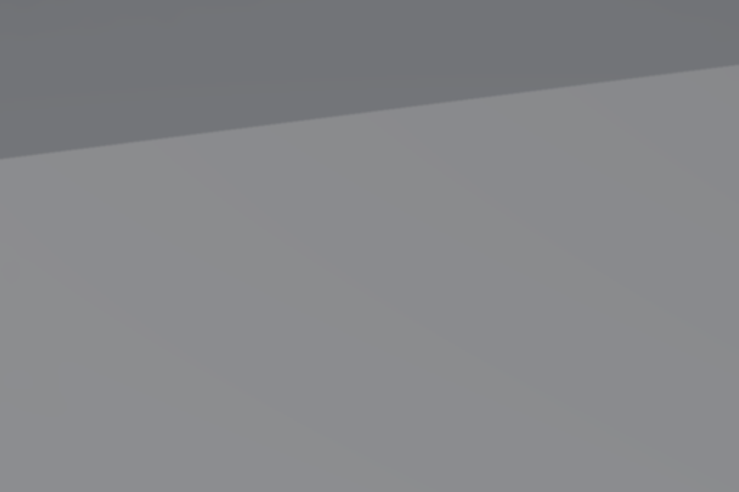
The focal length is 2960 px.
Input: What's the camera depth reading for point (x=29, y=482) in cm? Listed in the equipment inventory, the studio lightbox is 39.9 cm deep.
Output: 35 cm.
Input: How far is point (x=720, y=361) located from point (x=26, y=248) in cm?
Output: My estimate is 9.5 cm.
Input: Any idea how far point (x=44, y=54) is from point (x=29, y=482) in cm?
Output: Straight line: 11 cm.
